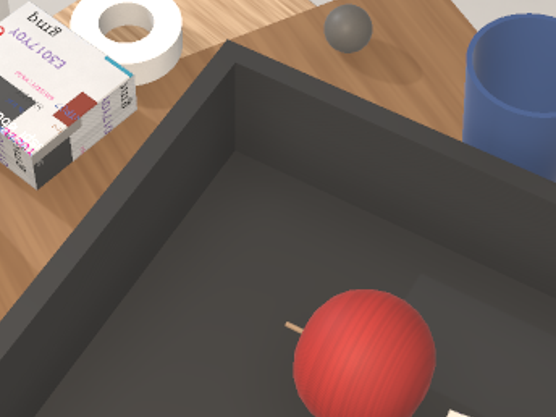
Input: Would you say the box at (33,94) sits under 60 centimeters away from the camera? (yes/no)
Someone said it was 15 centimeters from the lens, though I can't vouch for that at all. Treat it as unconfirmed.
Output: no
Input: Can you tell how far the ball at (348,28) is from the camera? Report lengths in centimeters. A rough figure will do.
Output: 84 centimeters
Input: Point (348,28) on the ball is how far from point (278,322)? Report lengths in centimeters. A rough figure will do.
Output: 19 centimeters
